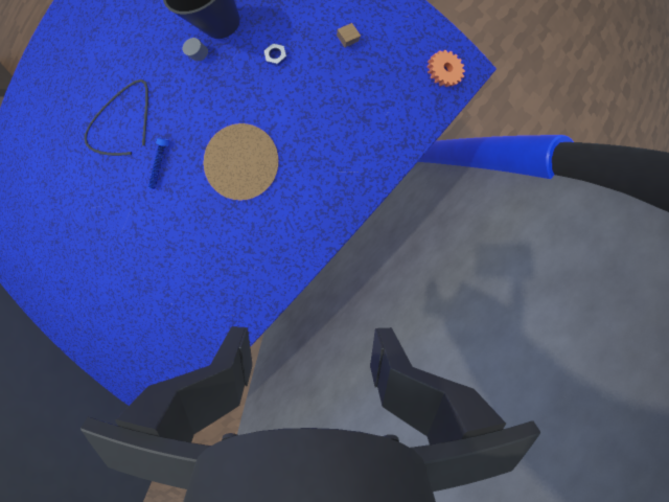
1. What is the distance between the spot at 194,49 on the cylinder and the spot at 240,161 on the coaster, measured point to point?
16.7 centimeters
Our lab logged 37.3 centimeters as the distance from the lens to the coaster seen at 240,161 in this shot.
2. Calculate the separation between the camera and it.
37.3 centimeters
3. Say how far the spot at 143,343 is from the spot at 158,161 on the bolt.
32.8 centimeters
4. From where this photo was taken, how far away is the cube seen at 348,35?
31.5 centimeters
